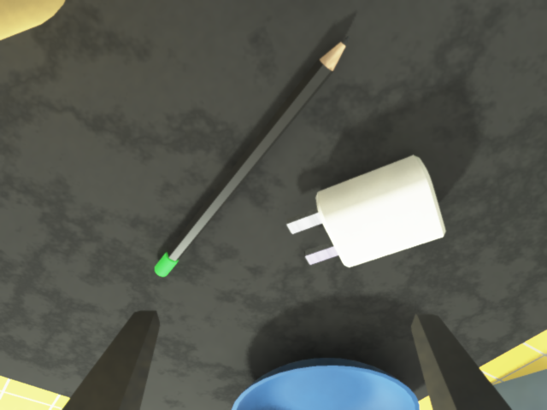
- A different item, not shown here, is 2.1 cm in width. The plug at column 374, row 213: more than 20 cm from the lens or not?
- Nope.
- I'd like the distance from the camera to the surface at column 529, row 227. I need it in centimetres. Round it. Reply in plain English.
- Estimated at 20 cm.
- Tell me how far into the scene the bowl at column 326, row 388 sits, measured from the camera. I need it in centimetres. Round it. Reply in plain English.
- I'd say 27 cm.
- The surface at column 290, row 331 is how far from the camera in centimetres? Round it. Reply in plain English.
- Roughly 24 cm.
